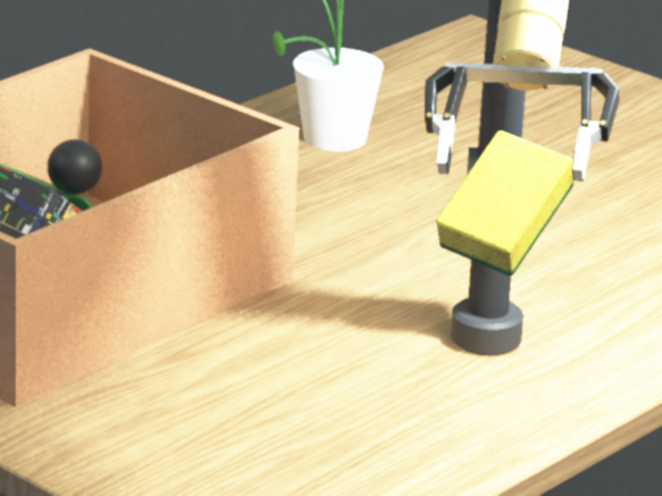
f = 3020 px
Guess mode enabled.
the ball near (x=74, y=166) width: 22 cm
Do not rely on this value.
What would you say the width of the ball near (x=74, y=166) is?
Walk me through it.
Distance ~ 304.8 cm
Edge pixels: (47, 167), (101, 167)
Span in the image = 101 - 47 = 54 px
Real span = distance * span in the image / focal length = 304.8 * 54 / 3020 = 5.5 cm
